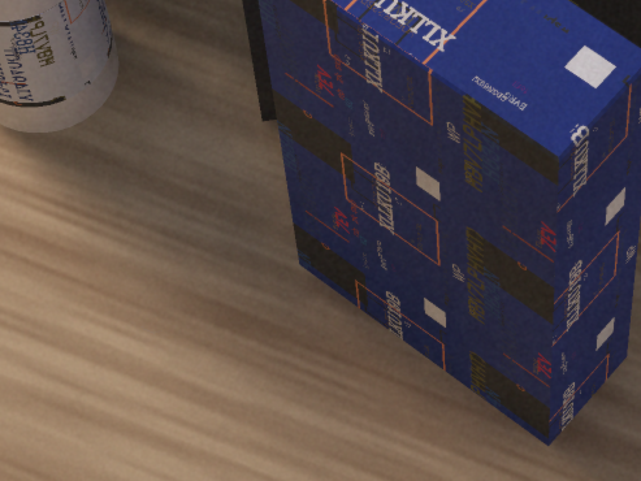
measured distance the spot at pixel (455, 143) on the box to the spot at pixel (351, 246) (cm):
10.6
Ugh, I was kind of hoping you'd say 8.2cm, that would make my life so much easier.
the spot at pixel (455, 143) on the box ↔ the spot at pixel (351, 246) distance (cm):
10.6
